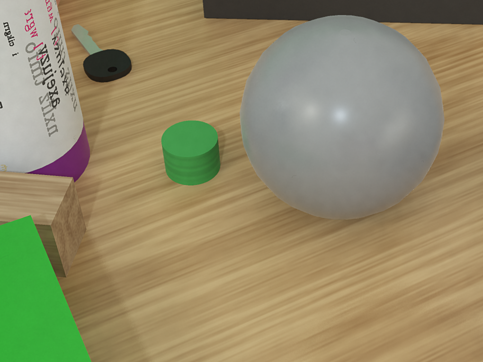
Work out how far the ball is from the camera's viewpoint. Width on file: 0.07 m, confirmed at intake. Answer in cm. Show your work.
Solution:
Real size ≈ 7.0 cm (your figure)
Edges: (270, 189), (413, 45)
Size in pixels = √((413 - 270)² + (189 - 45)²) = 203 px
Focal length ≈ 830 px
Distance from the camera = focal length · real size / size in pixels = 830 · 7.0 / 203 = 28.6 cm
